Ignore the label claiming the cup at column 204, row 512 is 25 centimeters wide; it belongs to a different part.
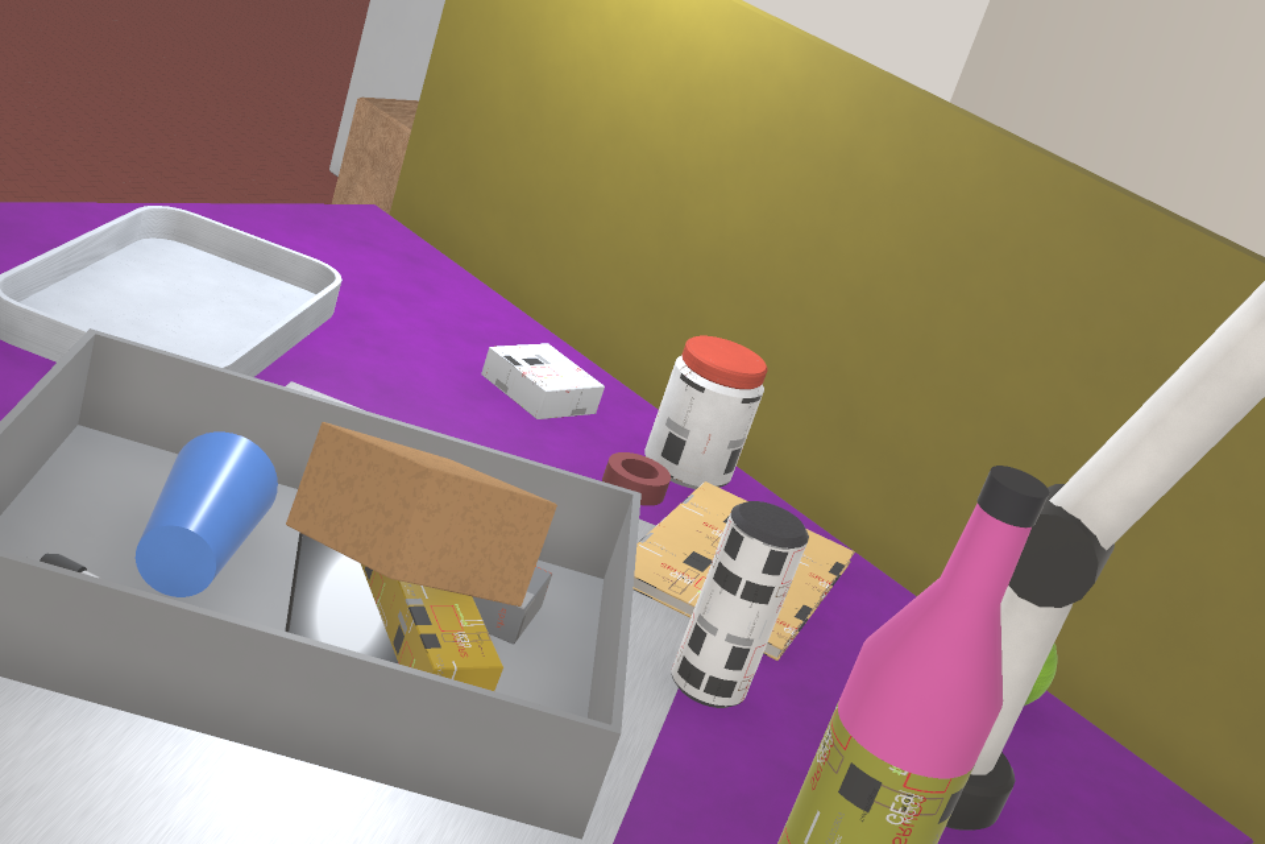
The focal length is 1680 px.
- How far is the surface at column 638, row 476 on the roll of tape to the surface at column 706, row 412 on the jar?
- 7.9 centimeters
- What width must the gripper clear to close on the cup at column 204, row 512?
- 6 centimeters
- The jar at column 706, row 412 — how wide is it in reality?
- 7.5 centimeters
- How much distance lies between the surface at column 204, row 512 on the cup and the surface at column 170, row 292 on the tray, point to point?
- 47.2 centimeters
